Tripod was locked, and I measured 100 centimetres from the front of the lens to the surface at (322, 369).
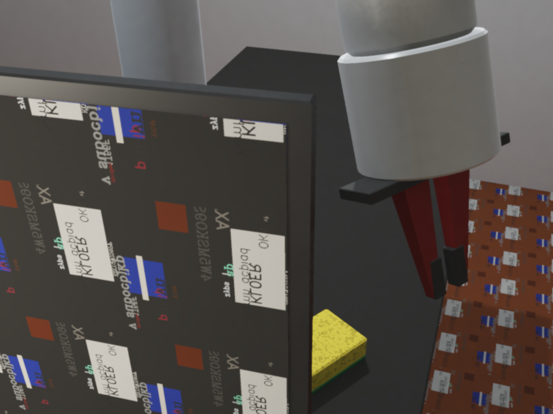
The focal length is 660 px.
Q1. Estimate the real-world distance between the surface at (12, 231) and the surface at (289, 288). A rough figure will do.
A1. 18 centimetres

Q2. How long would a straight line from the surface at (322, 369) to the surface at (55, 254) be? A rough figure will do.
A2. 66 centimetres

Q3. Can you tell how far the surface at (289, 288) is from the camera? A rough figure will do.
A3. 37 centimetres

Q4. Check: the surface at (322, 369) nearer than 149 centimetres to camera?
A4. yes

